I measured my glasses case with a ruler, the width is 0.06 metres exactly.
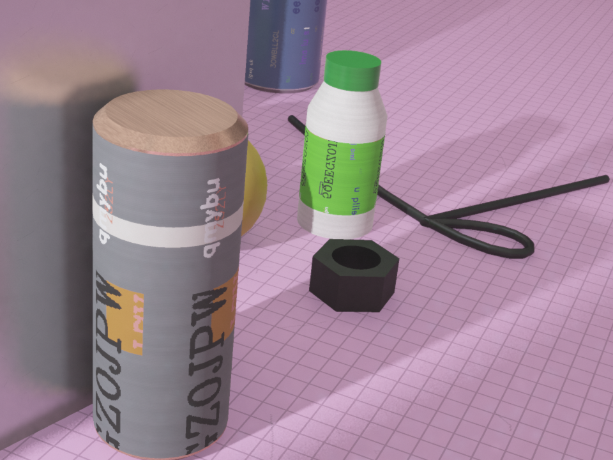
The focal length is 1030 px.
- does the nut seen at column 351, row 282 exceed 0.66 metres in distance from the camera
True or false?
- false
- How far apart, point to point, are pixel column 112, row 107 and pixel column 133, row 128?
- 0.02 metres
